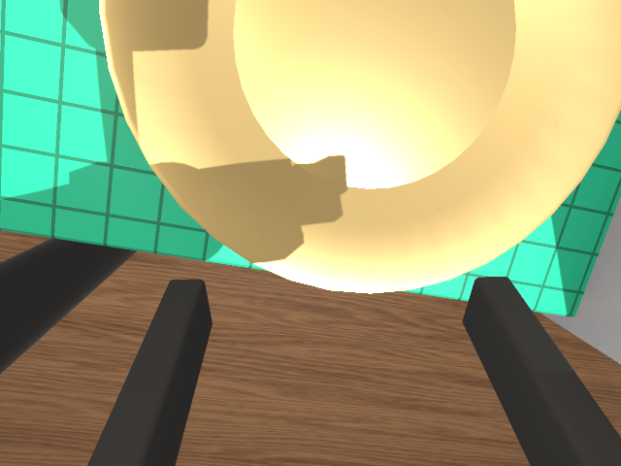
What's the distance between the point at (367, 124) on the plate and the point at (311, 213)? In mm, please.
58
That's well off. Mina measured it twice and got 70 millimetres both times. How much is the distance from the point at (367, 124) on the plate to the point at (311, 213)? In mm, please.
70
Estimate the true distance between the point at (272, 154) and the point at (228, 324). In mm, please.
1337
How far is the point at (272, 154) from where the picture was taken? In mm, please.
257
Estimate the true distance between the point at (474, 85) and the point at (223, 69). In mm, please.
167
